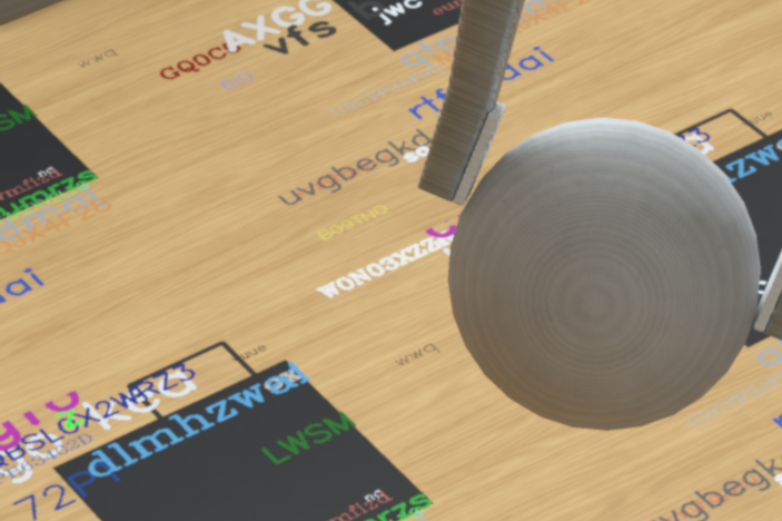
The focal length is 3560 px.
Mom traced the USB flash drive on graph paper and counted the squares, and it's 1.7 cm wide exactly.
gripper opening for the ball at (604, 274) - 6.5 cm
